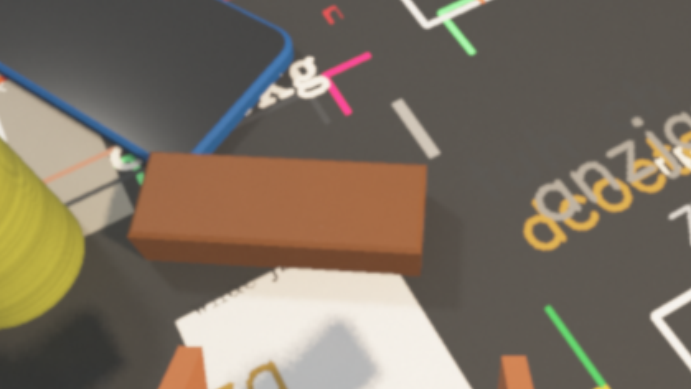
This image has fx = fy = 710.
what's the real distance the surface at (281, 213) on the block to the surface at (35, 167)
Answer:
Around 3.9 inches.
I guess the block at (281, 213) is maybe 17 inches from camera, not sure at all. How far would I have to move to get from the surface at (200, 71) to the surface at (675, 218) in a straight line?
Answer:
Around 6.7 inches.
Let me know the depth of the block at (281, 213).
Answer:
Around 8.5 inches.
